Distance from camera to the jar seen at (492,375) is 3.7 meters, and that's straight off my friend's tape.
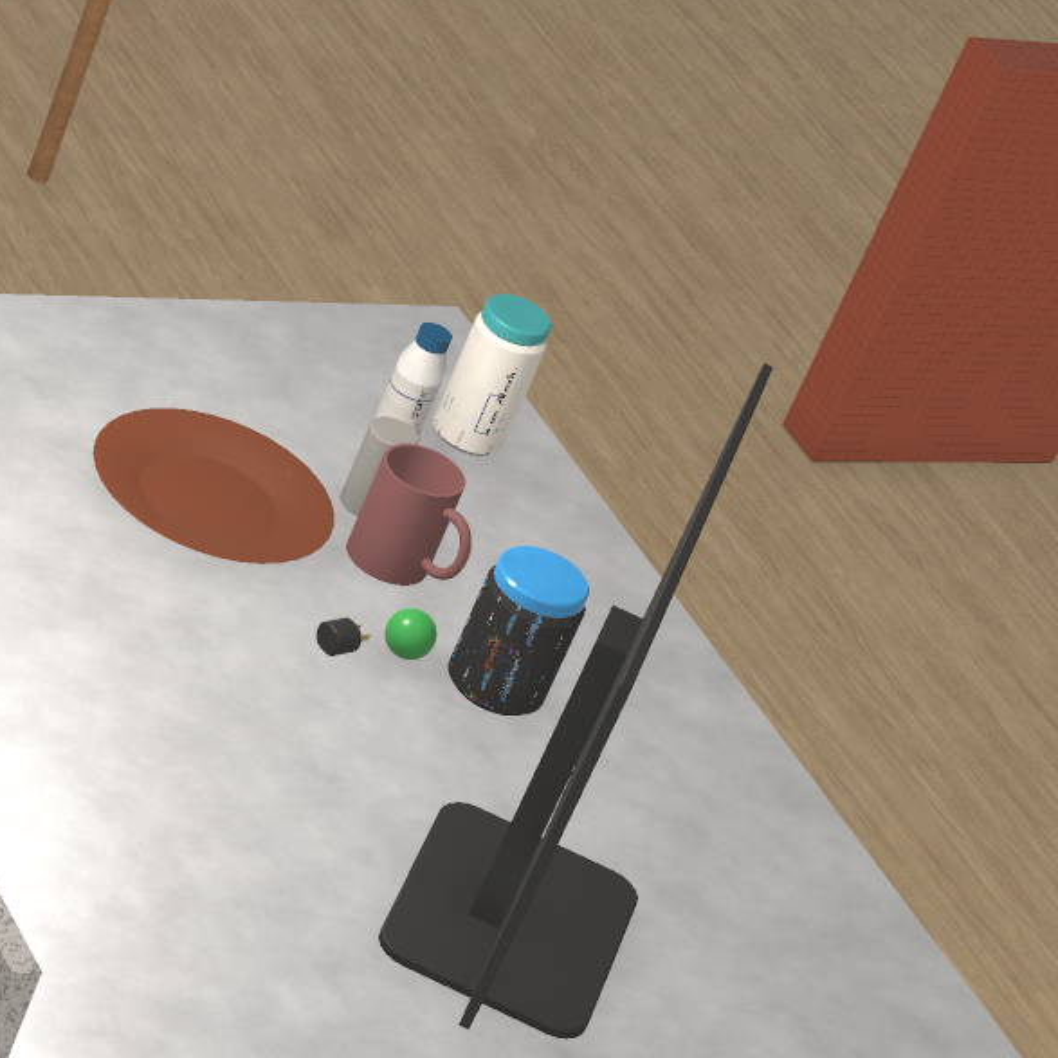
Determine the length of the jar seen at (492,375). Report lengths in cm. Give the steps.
Depth = 370.0 cm, as given
Edge pixels: (460, 449), (525, 300)
Apparent span = √((525 − 460)² + (449 − 300)²) = 163 px
Focal length ≈ 4170 px
True span = depth × apparent span ÷ focal length = 370.0 × 163 ÷ 4170 = 14.5 cm
